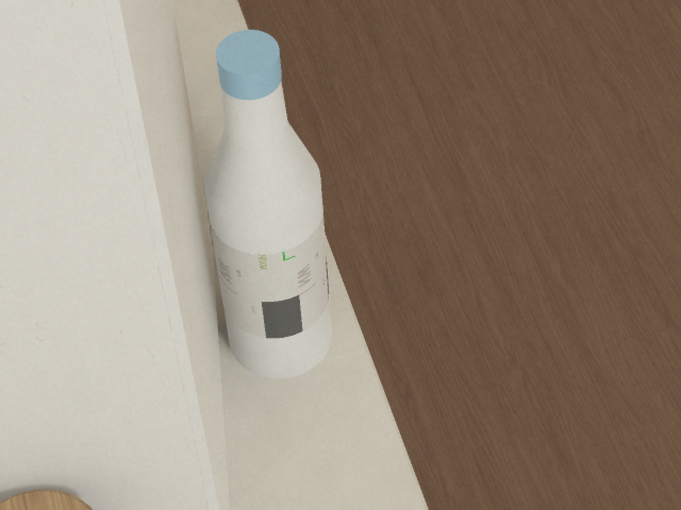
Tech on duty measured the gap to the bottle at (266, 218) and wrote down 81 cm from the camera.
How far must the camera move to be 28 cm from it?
53 cm

